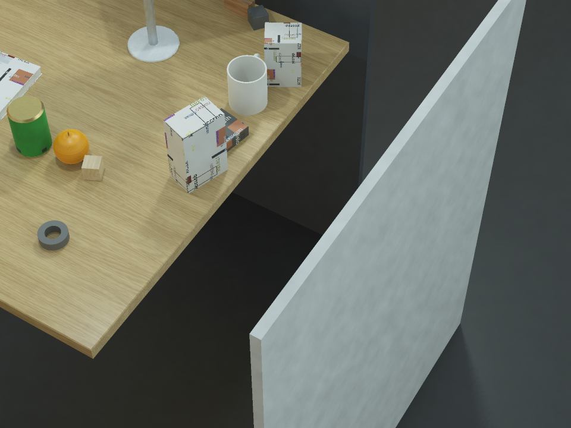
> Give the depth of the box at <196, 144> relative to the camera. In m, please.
About 2.25 m from the camera.
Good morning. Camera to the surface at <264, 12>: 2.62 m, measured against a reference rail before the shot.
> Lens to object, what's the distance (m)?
The depth is 2.62 m.
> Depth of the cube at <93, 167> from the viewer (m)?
The camera is 2.34 m from the cube at <93, 167>.
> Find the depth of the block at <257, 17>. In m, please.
That's 2.61 m.
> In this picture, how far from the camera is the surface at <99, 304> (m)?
It's 2.17 m away.
